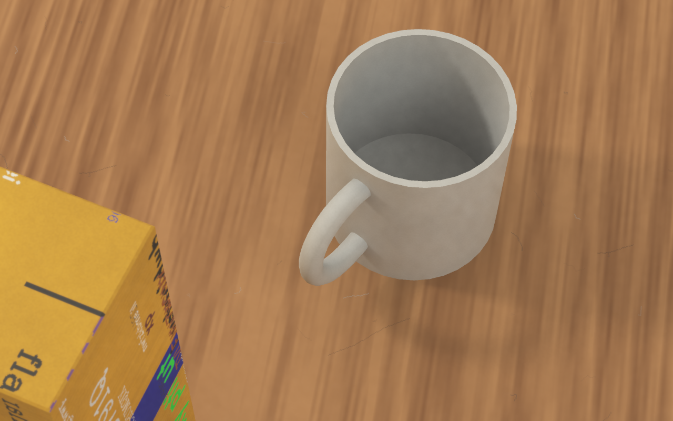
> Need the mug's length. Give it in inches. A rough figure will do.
4
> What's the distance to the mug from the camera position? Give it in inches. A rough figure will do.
26
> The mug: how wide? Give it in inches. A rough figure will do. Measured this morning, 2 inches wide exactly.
2
